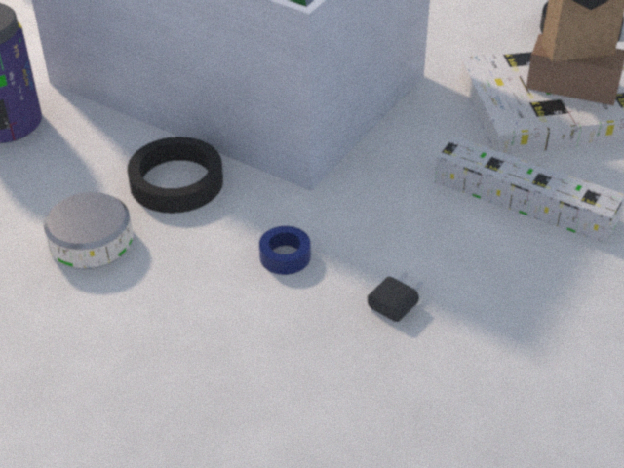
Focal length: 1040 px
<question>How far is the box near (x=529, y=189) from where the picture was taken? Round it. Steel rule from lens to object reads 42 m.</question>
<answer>42 m can't be right. It looks like about 42 inches.</answer>
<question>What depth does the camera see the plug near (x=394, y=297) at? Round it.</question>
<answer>39 inches</answer>
